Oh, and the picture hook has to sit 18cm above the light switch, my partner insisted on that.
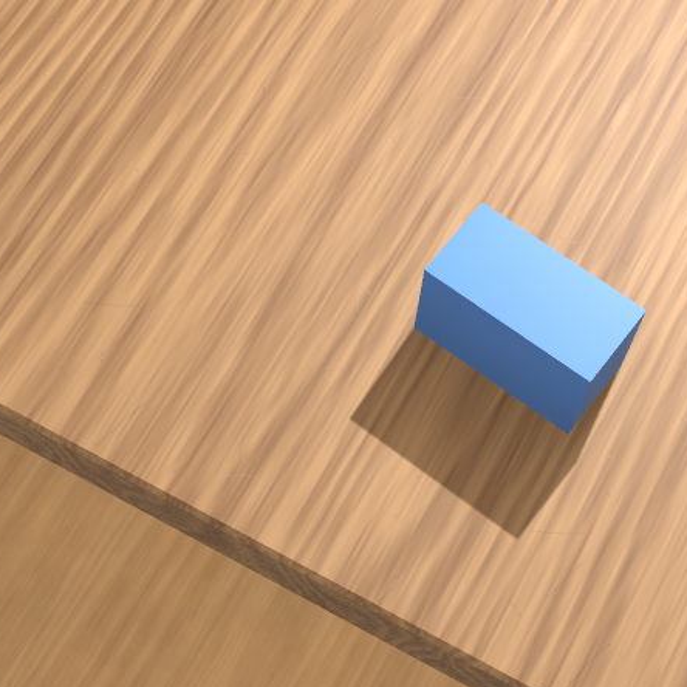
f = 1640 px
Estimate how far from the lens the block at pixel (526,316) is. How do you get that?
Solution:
Actual size ≈ 6.8 cm
Opposite edges: (438, 255), (611, 375)
Size in pixels = √((611 − 438)² + (375 − 255)²) = 211 px
Distance from the camera = focal length × actual size ÷ size in pixels = 1640 × 6.8 ÷ 211 = 52.9 cm
